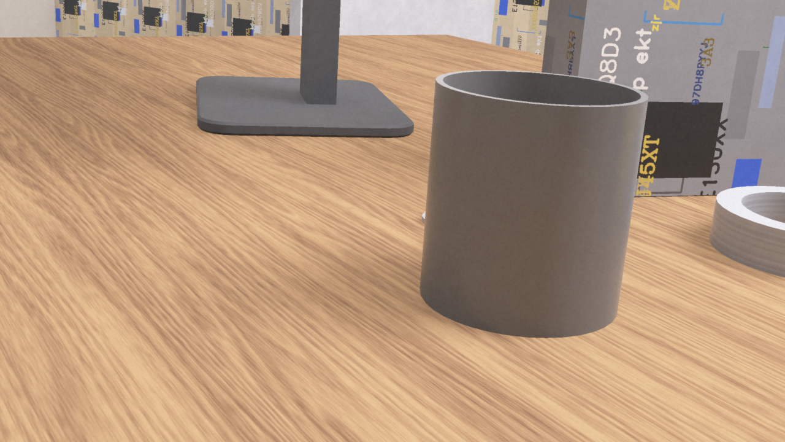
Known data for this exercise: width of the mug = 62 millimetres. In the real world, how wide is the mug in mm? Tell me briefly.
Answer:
According to the information above, 62 millimetres.
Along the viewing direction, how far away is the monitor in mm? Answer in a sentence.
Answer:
The camera is 581 millimetres from the monitor.
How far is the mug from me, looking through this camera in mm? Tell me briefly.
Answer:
267 millimetres from the camera.
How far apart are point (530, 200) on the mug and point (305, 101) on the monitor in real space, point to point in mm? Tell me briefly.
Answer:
334 millimetres
